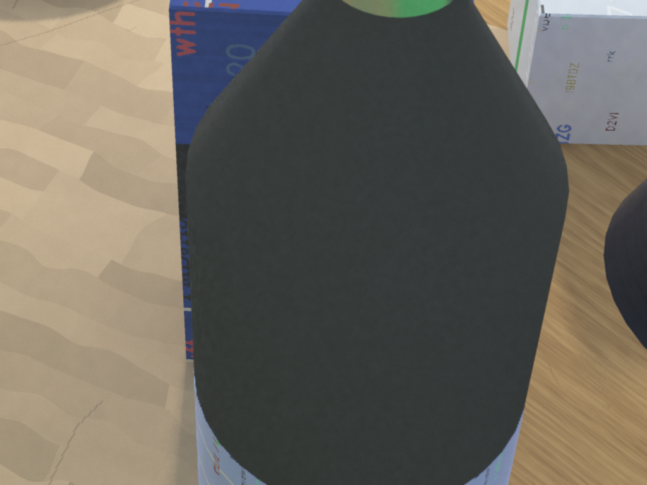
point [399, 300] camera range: 37.2 cm
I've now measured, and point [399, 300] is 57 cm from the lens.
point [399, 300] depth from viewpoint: 57 cm
